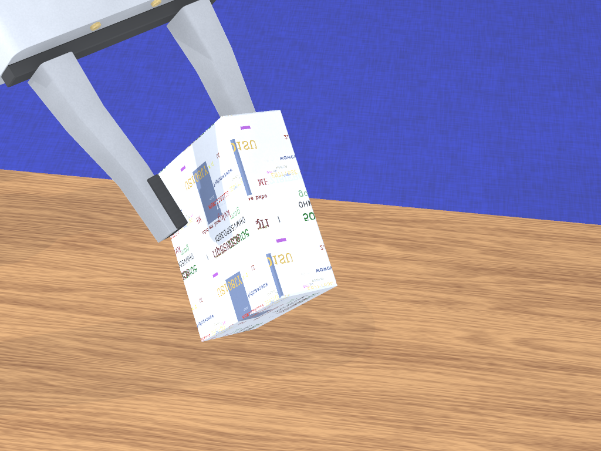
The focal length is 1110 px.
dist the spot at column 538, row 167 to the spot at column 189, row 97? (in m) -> I'd say 0.743 m.
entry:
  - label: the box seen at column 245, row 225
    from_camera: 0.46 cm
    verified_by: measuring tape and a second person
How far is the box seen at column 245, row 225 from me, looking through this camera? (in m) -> Roughly 0.46 m. The 0.46 cm figure must have the wrong number or unit.
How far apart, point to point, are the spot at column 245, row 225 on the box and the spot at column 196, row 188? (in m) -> Looks like 0.04 m.
